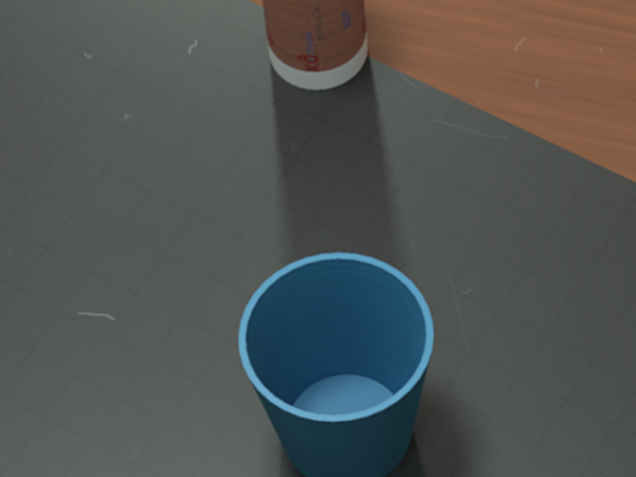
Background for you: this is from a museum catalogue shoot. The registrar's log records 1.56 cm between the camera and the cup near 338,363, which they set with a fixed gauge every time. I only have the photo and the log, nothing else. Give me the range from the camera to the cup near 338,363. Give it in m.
That 1.56 cm doesn't fit this picture. I'd estimate 1.56 m.

